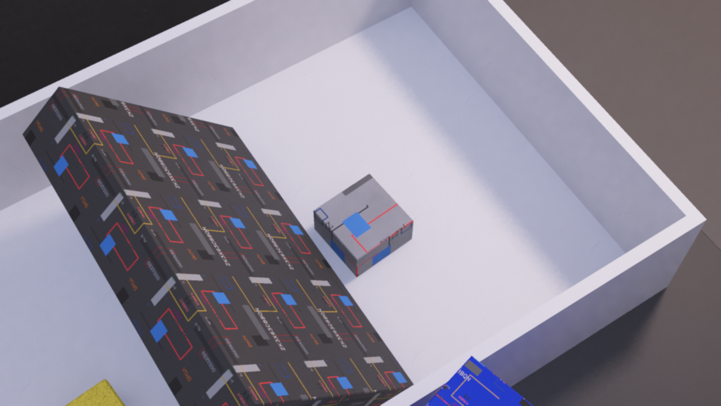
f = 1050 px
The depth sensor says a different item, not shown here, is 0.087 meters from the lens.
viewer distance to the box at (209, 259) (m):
0.766
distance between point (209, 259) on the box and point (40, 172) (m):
0.271
